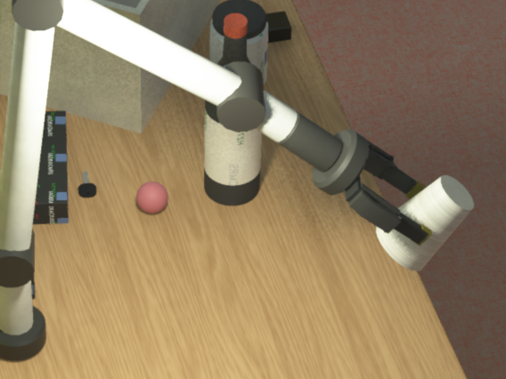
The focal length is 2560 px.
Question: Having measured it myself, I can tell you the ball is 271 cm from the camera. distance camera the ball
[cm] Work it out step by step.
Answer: Distance from the camera = 271.0 cm (from the question)
So the depth is 271.0 cm.
